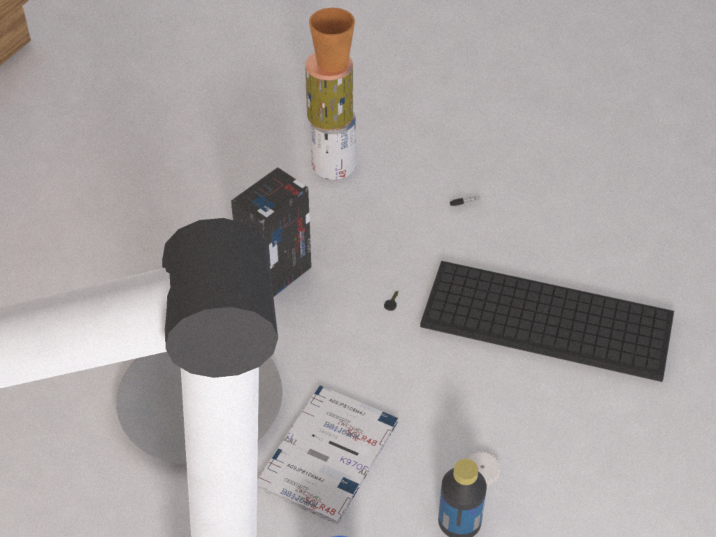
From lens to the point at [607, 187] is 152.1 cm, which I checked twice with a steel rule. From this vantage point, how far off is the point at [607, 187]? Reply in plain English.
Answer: In camera coordinates, the point at [607, 187] has a depth of 152.1 cm.
